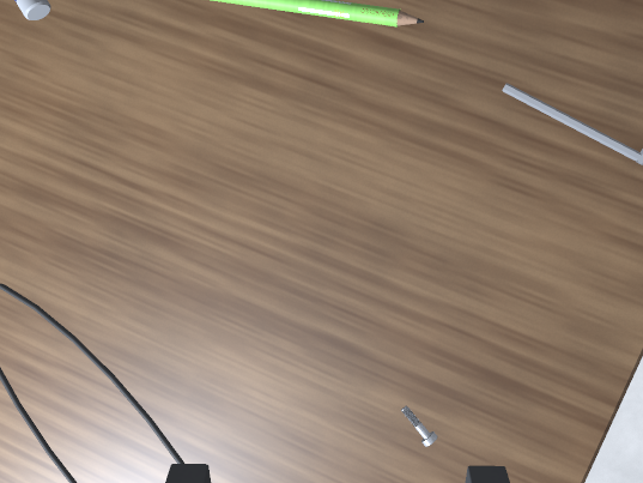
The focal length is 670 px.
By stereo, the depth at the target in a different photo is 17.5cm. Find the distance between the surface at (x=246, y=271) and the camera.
34cm
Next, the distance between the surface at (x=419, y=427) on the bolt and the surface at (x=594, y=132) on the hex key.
15.6cm
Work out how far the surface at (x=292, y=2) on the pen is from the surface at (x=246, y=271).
13.1cm
